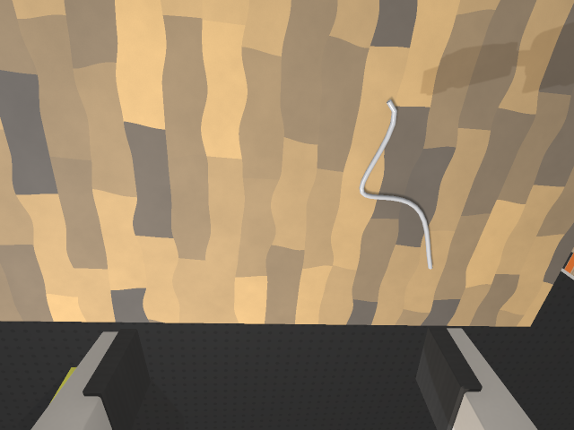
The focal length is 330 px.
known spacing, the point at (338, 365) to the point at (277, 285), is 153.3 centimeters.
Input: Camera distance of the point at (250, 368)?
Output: About 173.7 centimeters
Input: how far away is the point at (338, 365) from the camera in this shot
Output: About 178.1 centimeters
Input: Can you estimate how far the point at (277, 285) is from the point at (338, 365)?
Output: 153.3 centimeters
